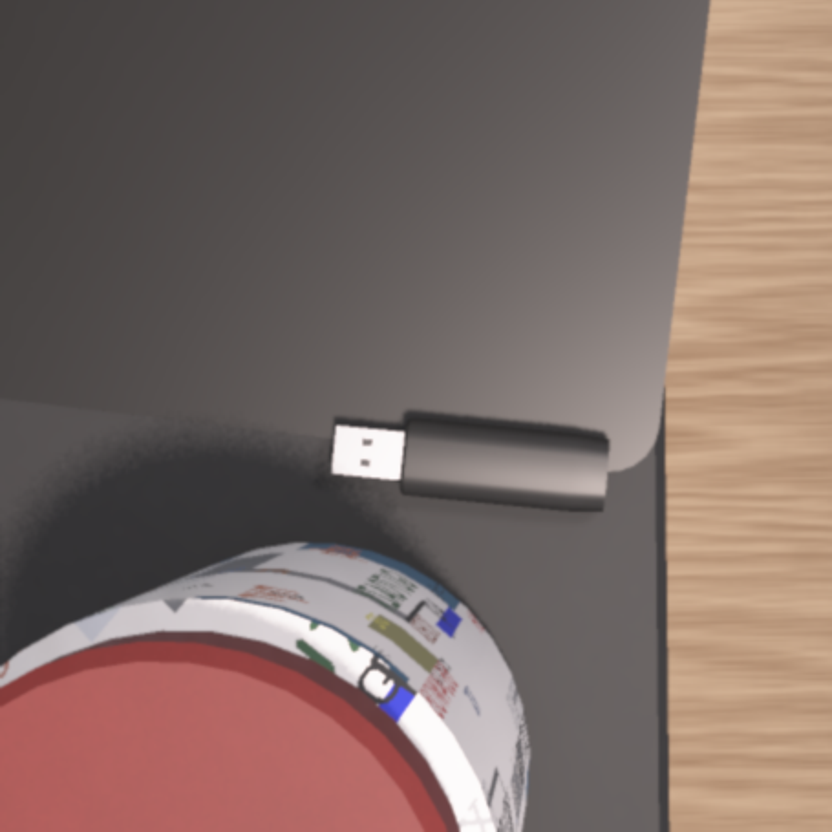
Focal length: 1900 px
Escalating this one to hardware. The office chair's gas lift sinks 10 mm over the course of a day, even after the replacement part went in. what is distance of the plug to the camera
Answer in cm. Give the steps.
True span ≈ 1.3 cm
Opposite edges: (466, 499), (473, 425)
Apparent span = √((473 - 466)² + (499 - 425)²) = 74 px
Distance from the camera = focal length · true span / apparent span = 1900 · 1.3 / 74 = 33.4 cm
